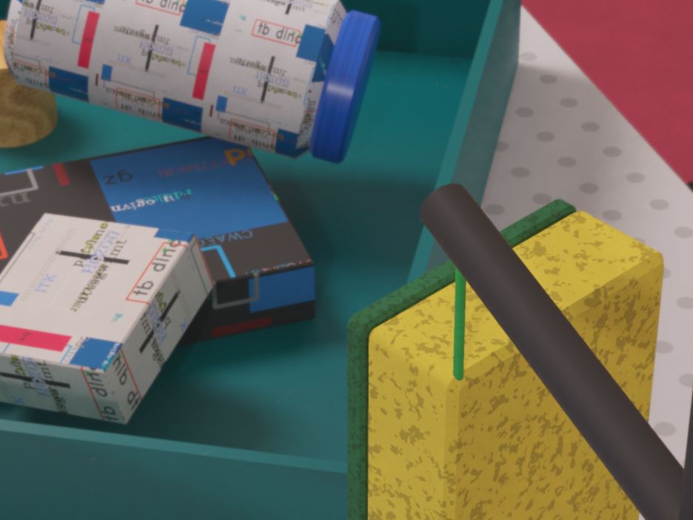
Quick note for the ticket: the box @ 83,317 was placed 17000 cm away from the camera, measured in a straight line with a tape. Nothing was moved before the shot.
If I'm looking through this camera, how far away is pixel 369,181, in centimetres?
100.5 cm
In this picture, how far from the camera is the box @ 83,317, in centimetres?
About 83.2 cm, going by the photo. Is 17000 cm a typo?
